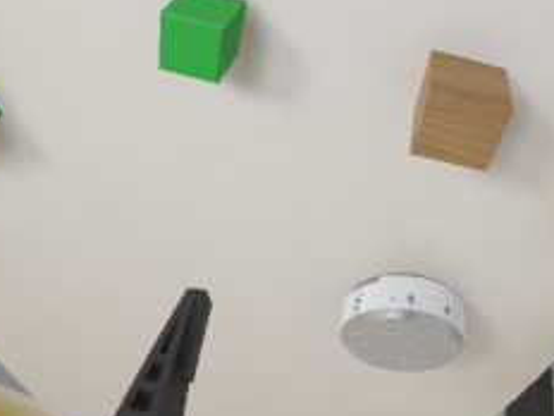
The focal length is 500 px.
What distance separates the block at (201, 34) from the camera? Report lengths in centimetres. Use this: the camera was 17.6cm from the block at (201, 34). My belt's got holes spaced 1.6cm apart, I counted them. The camera is 17.6 centimeters from the block at (201, 34).
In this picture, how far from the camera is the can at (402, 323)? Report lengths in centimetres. 27.1 centimeters.
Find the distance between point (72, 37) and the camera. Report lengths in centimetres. It's 22.3 centimeters away.
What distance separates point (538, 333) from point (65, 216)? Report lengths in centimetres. Straight line: 33.6 centimeters.
